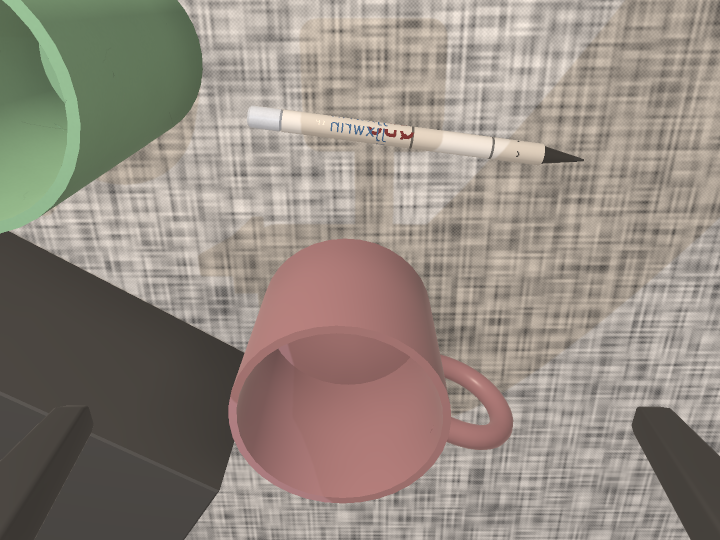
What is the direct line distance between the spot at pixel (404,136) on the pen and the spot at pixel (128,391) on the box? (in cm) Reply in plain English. 15.2 centimeters or so.
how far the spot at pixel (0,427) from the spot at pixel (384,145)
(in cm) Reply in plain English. approx 18.1 centimeters
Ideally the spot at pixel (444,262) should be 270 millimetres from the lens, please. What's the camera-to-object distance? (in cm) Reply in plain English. The depth is 27.3 centimeters.
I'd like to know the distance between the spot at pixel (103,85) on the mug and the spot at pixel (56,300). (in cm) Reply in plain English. Estimated: 13.5 centimeters.
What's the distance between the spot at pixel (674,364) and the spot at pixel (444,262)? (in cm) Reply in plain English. Roughly 13.3 centimeters in a straight line.
